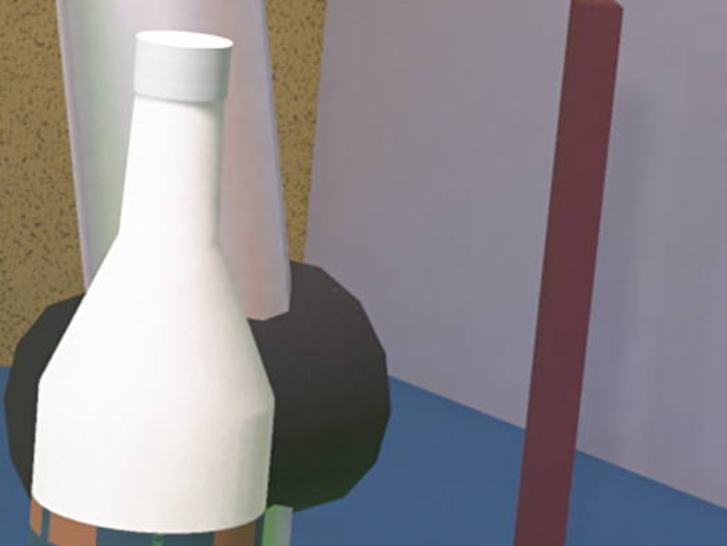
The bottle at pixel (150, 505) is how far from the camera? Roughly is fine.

~97 cm

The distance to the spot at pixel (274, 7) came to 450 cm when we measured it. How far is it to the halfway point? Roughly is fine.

225 cm

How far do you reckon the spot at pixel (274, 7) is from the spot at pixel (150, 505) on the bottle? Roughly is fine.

~357 cm

